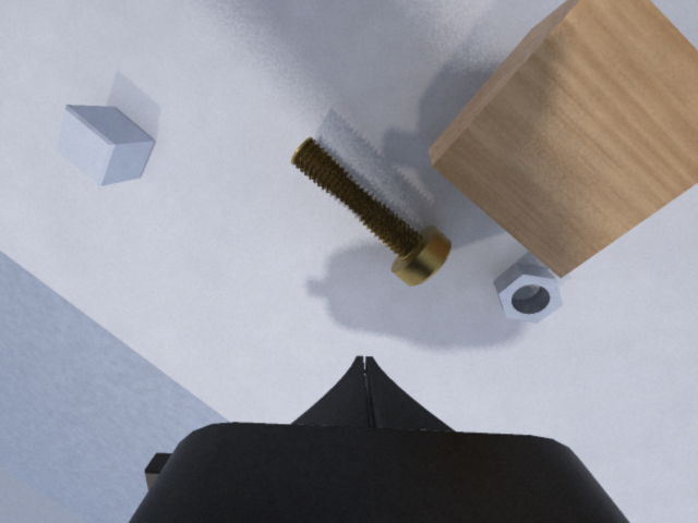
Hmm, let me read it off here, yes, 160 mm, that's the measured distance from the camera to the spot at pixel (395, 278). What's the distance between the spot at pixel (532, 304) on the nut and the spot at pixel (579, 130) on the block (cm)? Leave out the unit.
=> 9.3
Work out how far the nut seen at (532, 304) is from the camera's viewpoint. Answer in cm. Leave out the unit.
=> 14.4
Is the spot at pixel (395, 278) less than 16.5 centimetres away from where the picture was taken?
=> Yes
